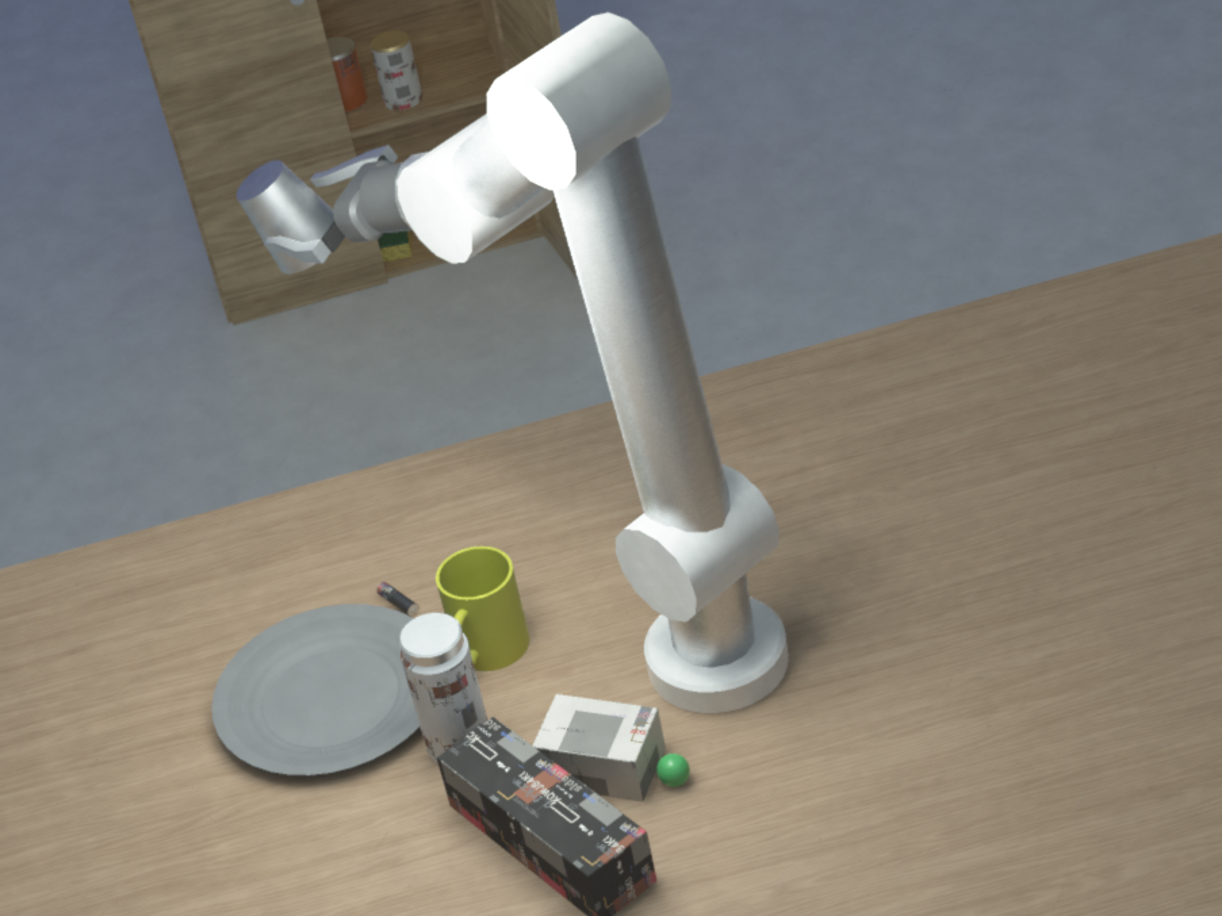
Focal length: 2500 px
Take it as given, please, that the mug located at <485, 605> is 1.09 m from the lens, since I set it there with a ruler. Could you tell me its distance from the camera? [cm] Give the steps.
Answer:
Distance ≈ 109.0 cm (given)
Answer: 109.0 cm
